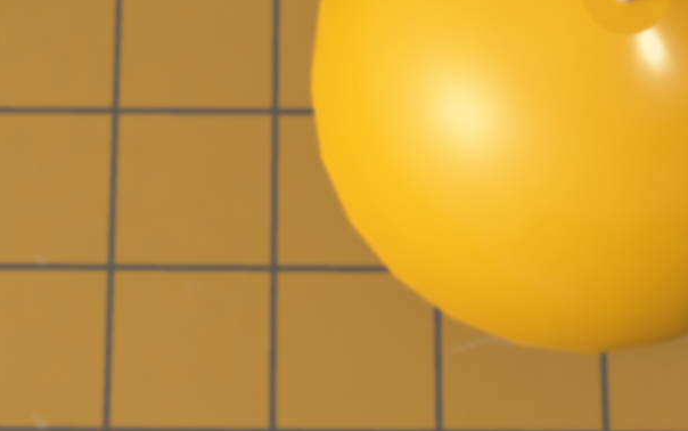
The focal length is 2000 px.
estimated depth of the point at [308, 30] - 29 cm
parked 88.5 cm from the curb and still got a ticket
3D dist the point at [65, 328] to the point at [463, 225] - 7.2 cm
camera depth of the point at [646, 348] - 28.1 cm
